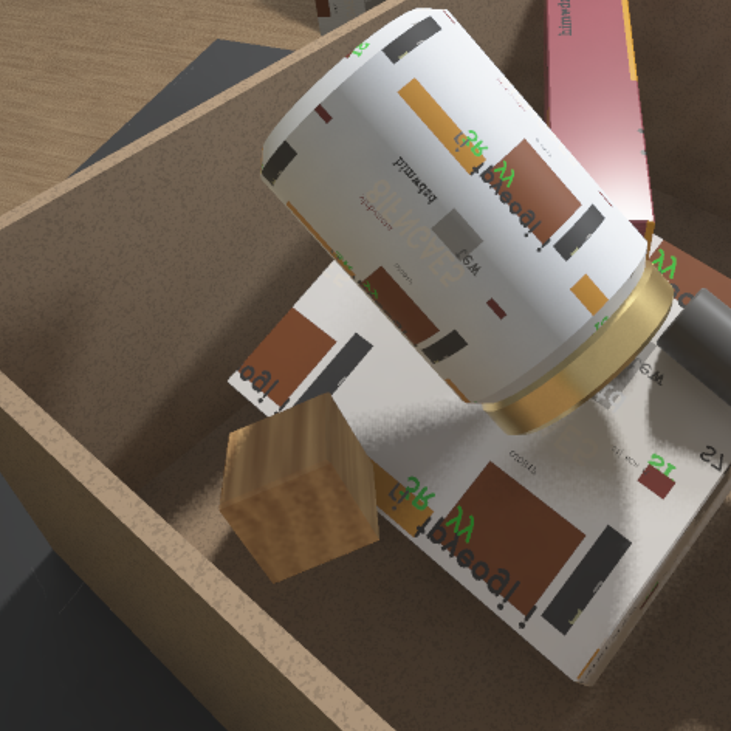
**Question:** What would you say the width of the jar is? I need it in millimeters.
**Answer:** 78

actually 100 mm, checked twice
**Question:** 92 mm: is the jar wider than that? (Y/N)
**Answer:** Y.

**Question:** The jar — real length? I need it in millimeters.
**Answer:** 160

